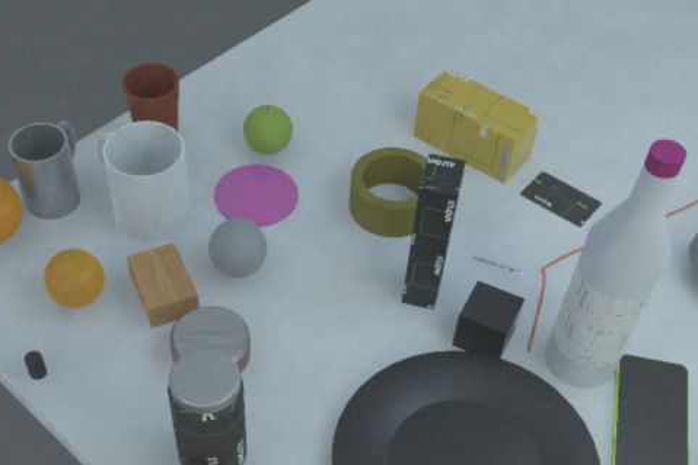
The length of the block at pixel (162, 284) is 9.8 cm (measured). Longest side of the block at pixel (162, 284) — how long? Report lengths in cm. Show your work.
True span: about 9.8 cm (your figure)
No estimate is needed, so the answer is 9.8 cm.
